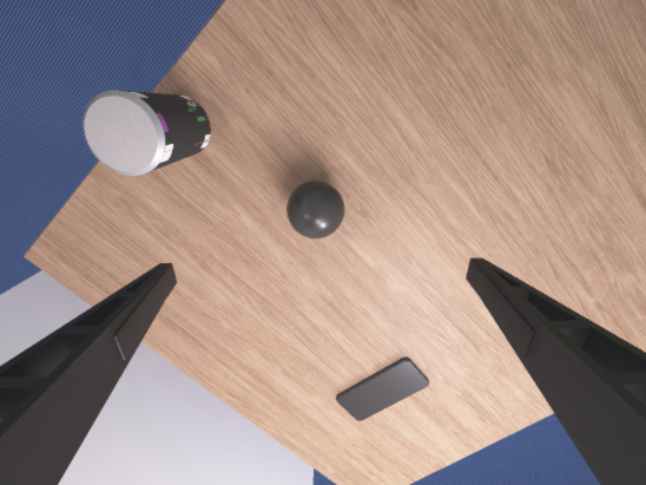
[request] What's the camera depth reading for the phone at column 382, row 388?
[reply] About 50.6 cm from the camera.
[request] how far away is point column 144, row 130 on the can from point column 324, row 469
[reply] It's about 64 cm.
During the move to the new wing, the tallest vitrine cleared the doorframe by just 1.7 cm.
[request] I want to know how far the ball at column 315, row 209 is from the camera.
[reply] About 32.6 cm.
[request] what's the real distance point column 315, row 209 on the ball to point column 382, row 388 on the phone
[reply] Estimated: 33.5 cm.
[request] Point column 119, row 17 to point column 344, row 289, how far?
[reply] Roughly 117.9 cm in a straight line.
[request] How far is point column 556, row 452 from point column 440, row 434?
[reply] Around 184.5 cm, point to point.
